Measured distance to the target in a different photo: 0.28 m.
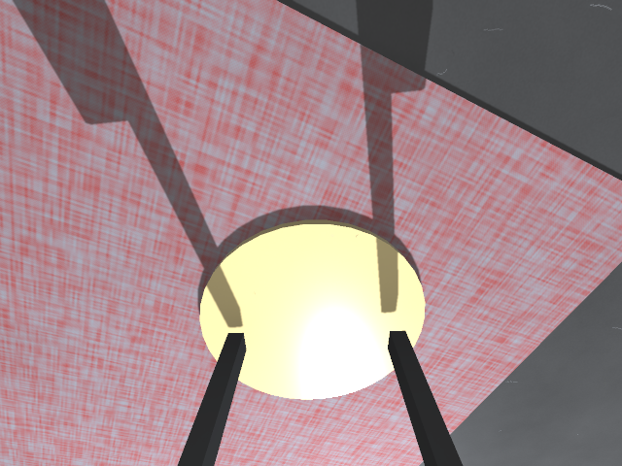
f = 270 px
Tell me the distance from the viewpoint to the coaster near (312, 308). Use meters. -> 0.114 m
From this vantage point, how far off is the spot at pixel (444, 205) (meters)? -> 0.102 m
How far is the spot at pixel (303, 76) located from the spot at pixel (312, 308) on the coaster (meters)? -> 0.087 m
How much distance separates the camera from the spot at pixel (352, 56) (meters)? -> 0.081 m
